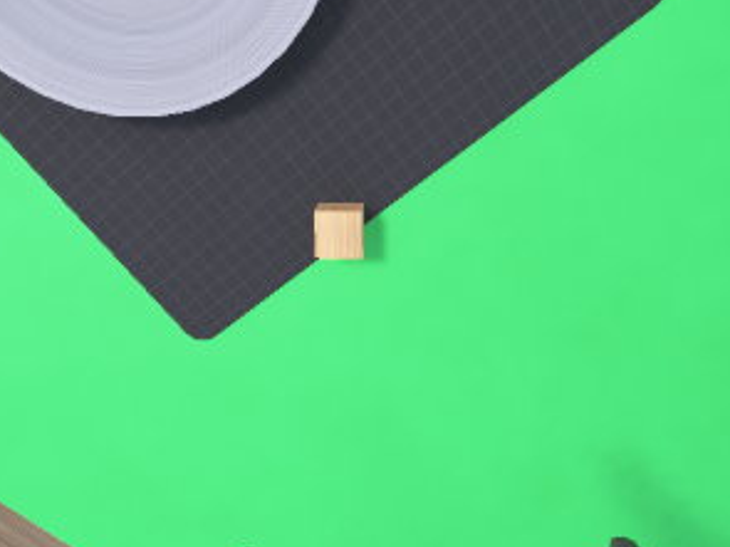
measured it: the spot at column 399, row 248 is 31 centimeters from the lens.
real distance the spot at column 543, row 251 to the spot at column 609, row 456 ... 12.3 centimeters
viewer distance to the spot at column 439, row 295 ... 31.6 centimeters
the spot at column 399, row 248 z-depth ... 31 centimeters
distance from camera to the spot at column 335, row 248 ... 28.9 centimeters
